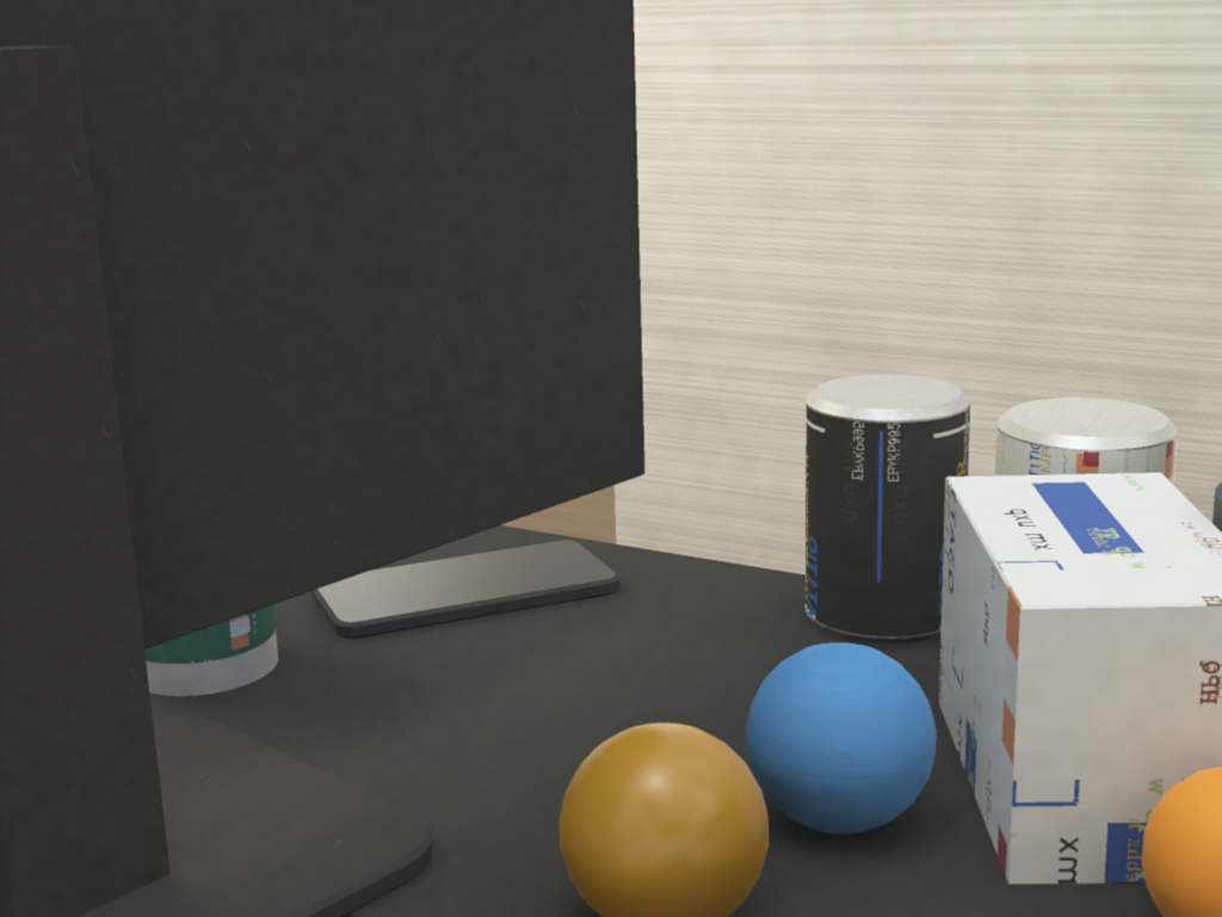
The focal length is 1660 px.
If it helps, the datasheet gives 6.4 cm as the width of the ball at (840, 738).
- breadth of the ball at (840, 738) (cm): 6.4
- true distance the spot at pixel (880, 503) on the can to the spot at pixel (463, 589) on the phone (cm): 21.2
